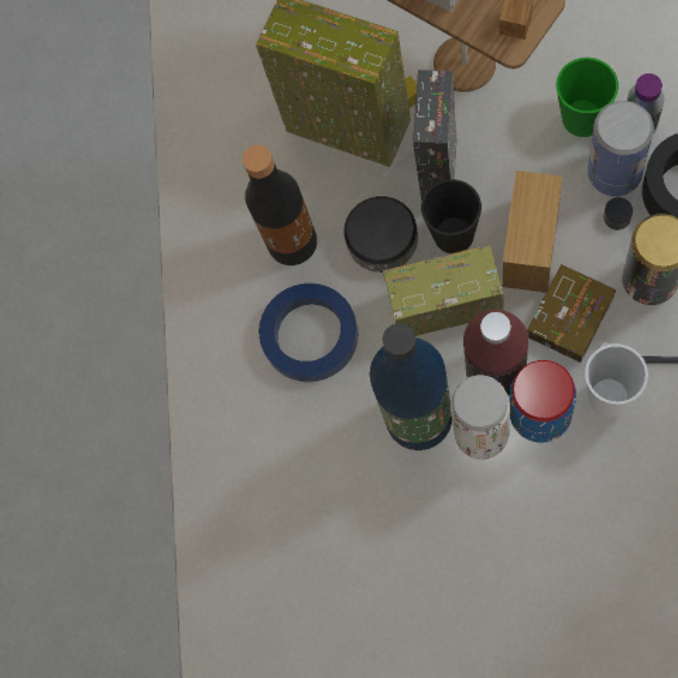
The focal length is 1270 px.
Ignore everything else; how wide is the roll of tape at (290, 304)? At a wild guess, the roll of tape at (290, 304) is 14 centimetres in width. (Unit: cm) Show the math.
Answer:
Depth ~ 145.1 cm
Opposite edges: (266, 354), (352, 311)
Apparent size = sqrt((352 - 266)**2 + (354 - 311)**2) = 96 px
Physical size = depth * apparent size / focal length = 145.1 * 96 / 1270 = 11.0 cm
